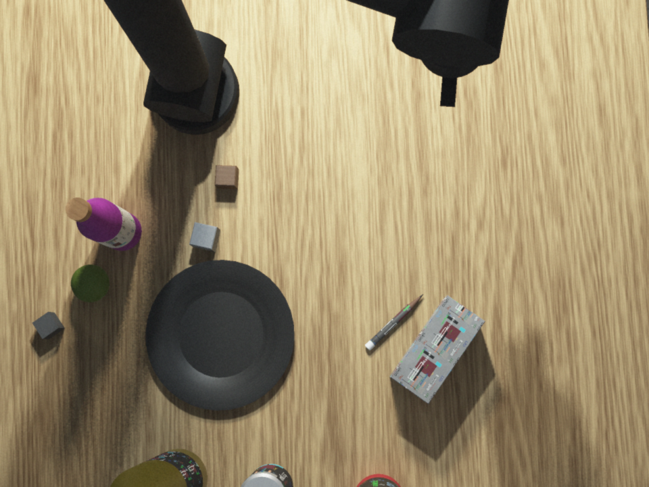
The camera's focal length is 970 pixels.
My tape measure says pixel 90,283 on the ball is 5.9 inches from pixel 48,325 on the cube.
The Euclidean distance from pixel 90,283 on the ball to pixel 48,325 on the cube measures 5.9 inches.
